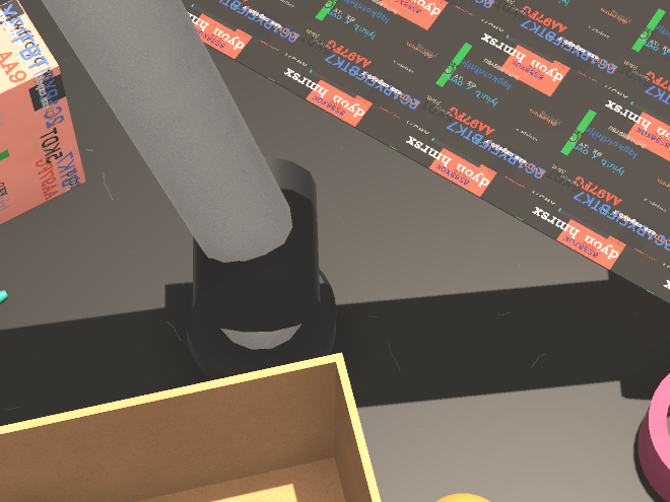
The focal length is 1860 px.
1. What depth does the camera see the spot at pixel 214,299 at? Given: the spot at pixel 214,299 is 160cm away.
160cm.
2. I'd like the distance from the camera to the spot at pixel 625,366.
178.7cm.
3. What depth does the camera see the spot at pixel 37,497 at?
165cm.
